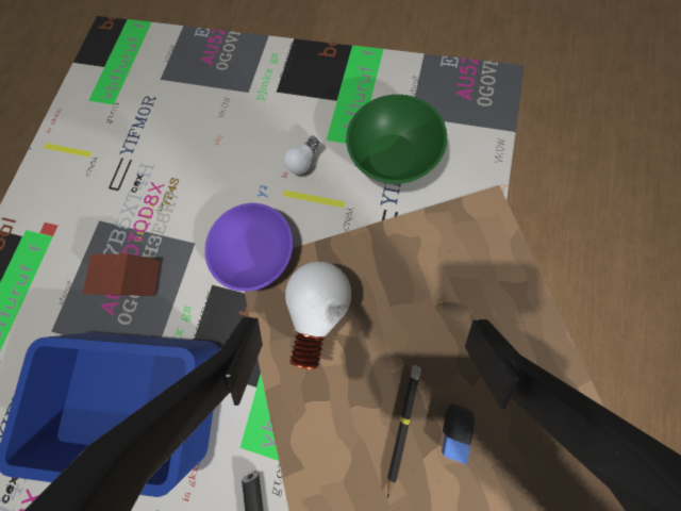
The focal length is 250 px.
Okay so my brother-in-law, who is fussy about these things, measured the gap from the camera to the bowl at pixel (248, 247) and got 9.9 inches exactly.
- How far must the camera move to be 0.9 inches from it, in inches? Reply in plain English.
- It works out to 9 inches.
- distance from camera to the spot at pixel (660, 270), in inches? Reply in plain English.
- It's 32.4 inches away.
